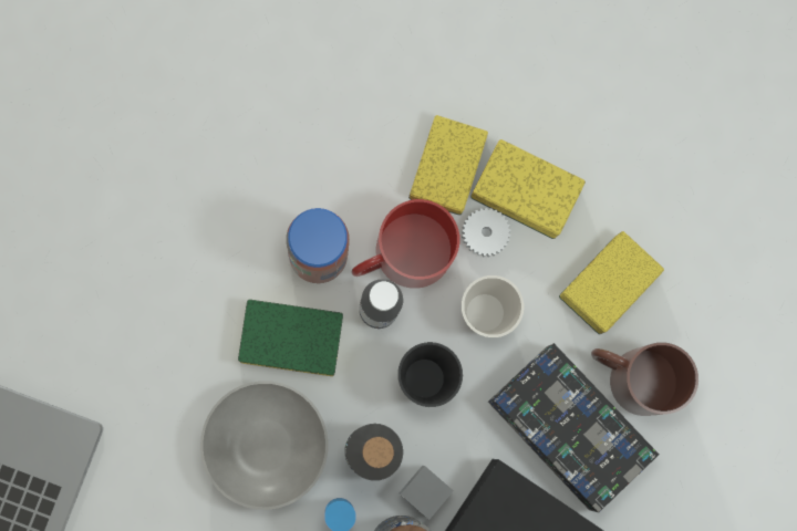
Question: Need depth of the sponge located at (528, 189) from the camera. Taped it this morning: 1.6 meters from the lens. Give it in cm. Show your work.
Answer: Depth = 160.0 cm (from the question)
Answer: 160.0 cm
